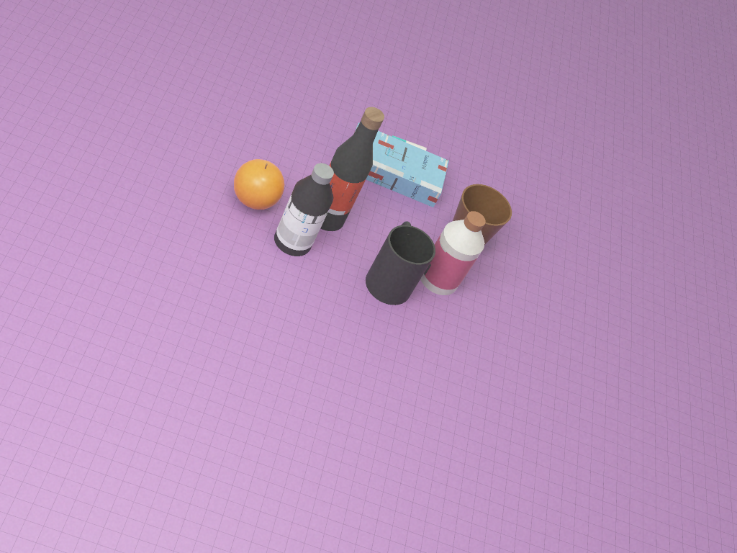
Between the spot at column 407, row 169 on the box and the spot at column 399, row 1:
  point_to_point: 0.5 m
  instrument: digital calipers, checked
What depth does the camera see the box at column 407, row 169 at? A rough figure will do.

around 1.6 m

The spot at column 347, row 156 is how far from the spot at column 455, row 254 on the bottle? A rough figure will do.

around 0.2 m

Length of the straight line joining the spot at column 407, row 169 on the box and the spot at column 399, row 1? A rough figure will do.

0.5 m

